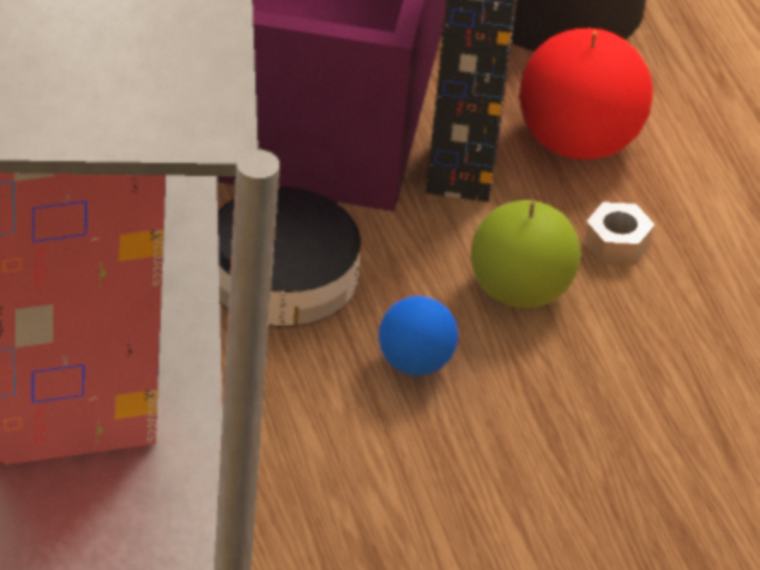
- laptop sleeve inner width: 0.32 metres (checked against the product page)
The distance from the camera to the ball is 1.87 metres.
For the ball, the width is 0.04 metres.
